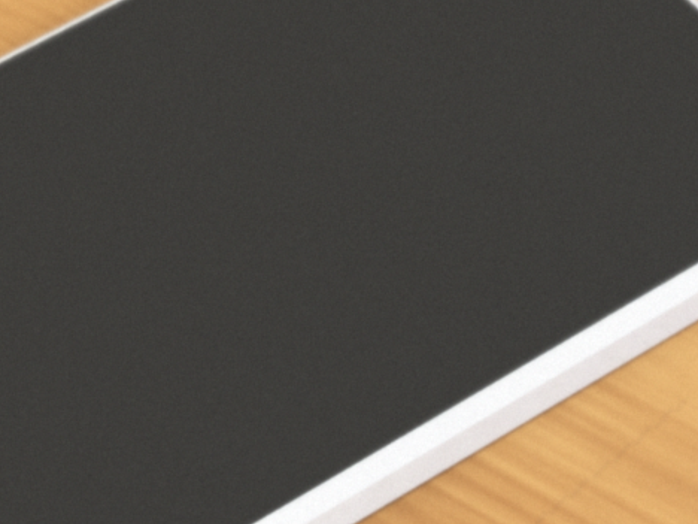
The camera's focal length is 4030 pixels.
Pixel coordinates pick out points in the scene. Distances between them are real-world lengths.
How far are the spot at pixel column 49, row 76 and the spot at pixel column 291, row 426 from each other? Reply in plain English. The distance is about 56 mm.
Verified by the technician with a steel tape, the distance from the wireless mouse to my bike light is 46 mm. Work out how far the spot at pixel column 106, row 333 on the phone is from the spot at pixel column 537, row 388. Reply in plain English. About 45 mm apart.
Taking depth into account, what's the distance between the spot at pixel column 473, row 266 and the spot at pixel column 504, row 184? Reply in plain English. approx 12 mm
